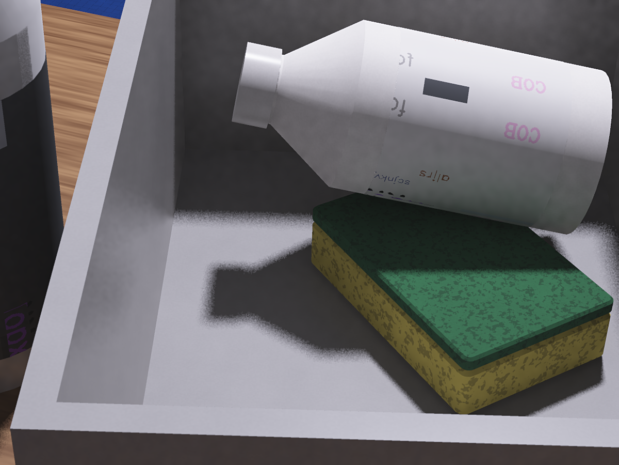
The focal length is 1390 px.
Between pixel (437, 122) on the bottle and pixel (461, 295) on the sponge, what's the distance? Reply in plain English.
About 0.062 m apart.
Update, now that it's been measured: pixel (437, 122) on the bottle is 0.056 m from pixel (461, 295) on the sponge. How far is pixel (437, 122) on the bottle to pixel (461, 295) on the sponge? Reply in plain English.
Based on your figure, 0.056 m.
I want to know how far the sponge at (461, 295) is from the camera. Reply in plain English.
That's 0.444 m.
